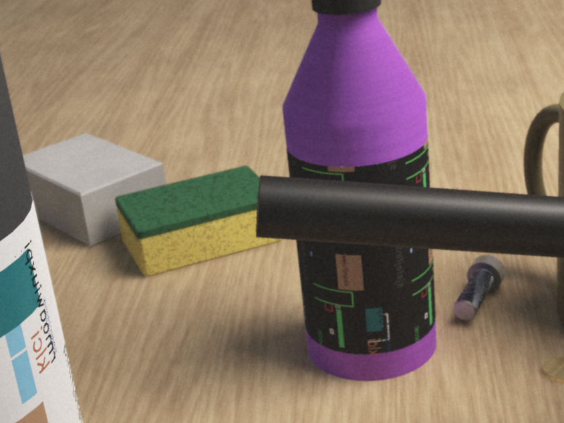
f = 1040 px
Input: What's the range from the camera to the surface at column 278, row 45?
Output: The z-distance from the camera to the surface at column 278, row 45 is 102.2 centimeters.
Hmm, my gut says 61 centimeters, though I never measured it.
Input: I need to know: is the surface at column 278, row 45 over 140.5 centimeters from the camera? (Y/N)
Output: N
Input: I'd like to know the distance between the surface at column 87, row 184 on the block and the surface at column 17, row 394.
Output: The straight-line distance between the surface at column 87, row 184 on the block and the surface at column 17, row 394 is 33.8 centimeters.
